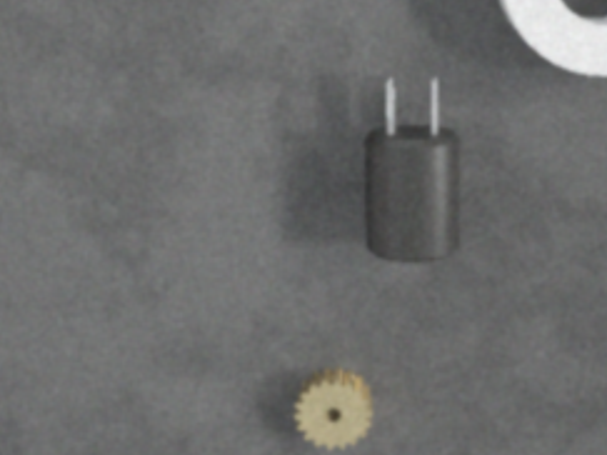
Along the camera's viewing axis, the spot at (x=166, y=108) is 295 mm out.
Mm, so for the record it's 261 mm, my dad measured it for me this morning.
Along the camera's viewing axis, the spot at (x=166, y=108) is 261 mm out.
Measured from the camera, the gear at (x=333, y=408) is 284 mm away.
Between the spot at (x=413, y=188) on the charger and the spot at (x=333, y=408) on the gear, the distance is 80 mm.
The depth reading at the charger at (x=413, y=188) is 239 mm.
